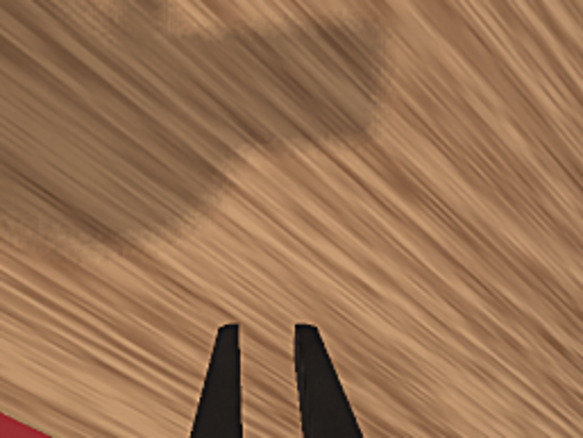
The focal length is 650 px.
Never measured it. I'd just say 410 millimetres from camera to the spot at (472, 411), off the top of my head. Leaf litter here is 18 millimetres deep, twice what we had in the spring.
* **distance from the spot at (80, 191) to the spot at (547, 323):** 351 millimetres
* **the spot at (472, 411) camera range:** 519 millimetres
